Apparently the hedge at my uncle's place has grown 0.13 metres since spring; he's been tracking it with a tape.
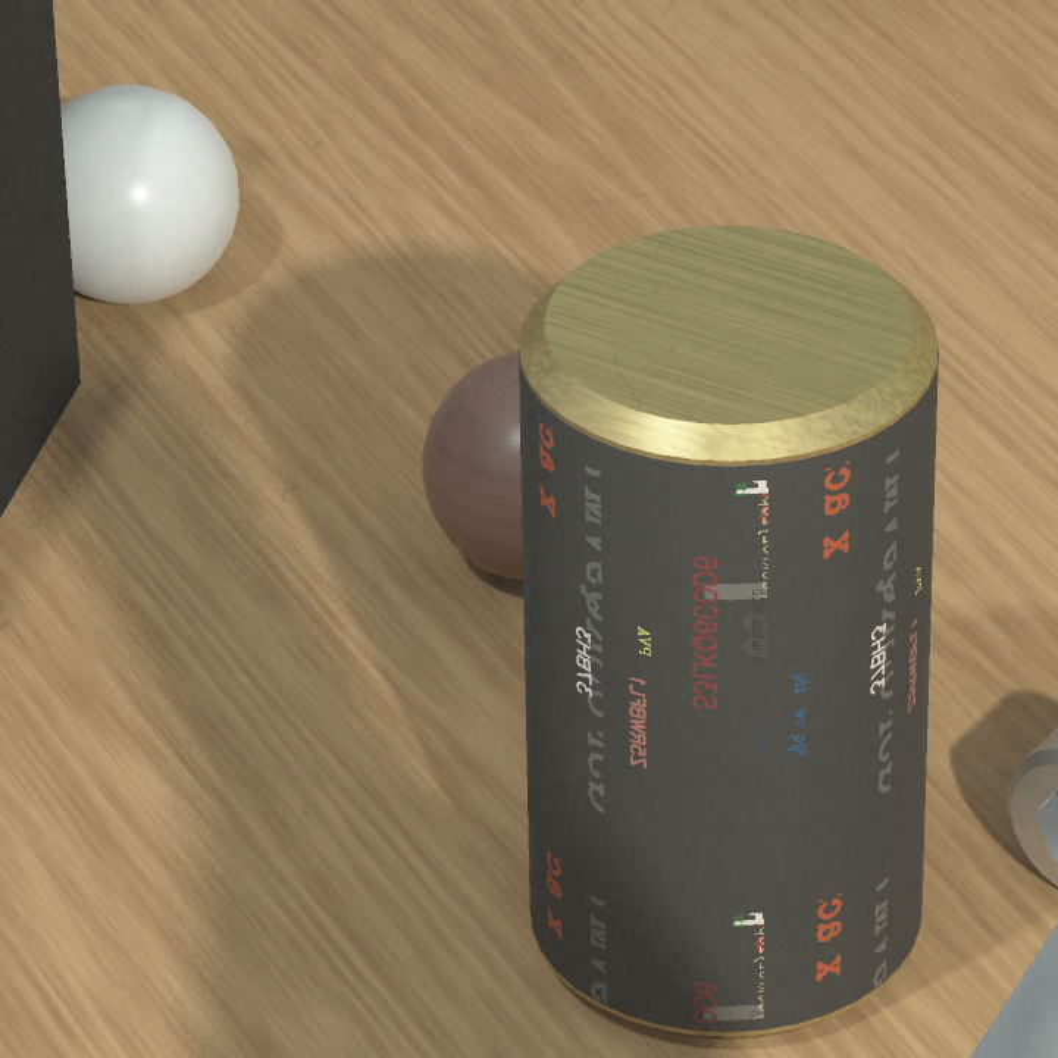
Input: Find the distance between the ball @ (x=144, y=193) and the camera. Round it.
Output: 1.09 metres
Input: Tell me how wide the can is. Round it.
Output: 0.06 metres
